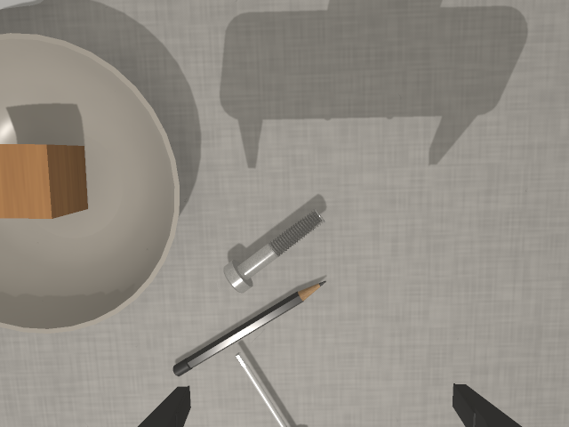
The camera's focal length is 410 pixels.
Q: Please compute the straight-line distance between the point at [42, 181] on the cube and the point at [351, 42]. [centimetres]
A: Roughly 21 centimeters
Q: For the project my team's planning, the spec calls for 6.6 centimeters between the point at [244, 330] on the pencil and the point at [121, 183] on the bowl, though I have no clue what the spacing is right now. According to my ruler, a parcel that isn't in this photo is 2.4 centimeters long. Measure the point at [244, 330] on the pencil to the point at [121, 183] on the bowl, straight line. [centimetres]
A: Roughly 13.4 centimeters
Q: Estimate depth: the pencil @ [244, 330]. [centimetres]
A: Roughly 29 centimeters
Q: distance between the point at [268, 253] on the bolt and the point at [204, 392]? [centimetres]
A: Roughly 12.4 centimeters
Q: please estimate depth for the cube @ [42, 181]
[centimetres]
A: Roughly 23.7 centimeters
